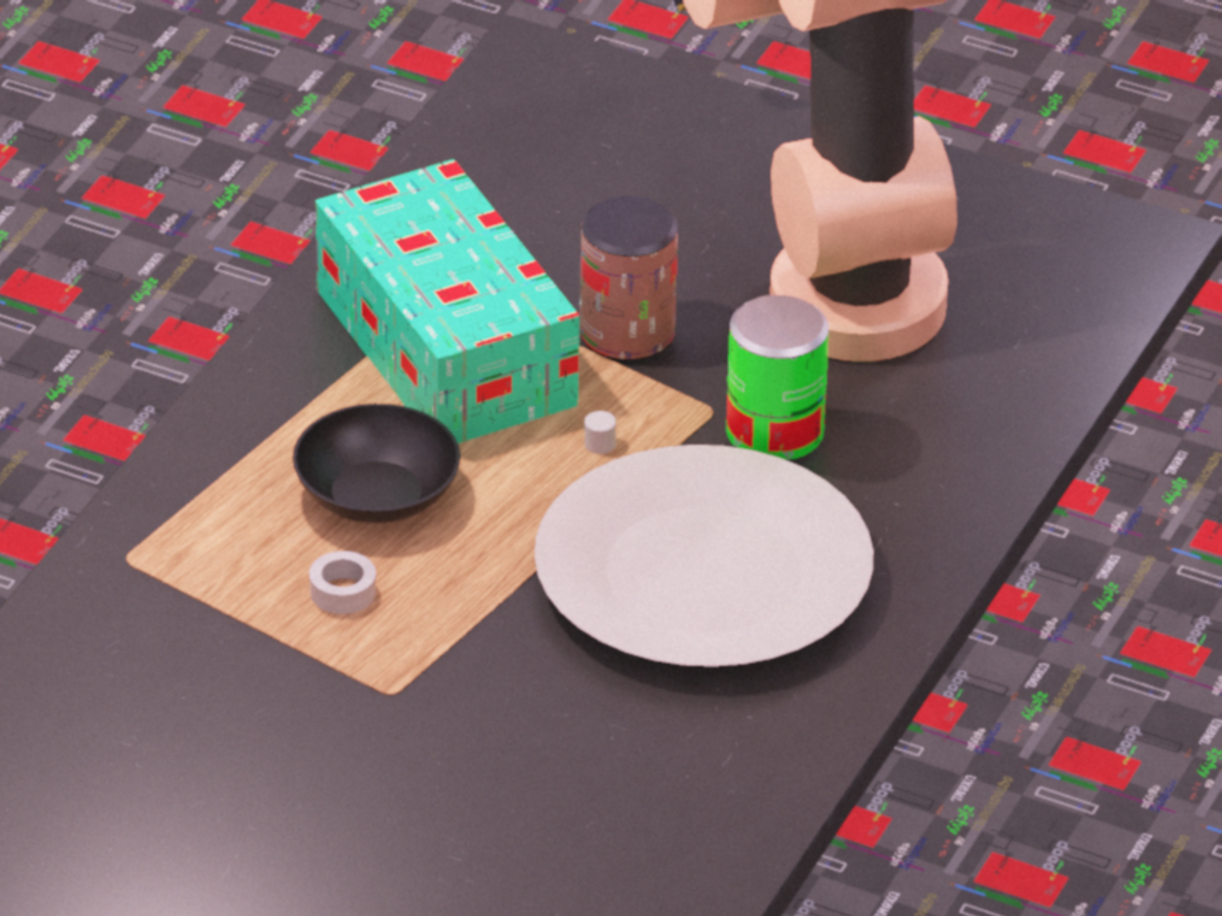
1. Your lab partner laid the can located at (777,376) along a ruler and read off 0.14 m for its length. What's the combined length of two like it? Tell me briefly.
It works out to 0.28 m.
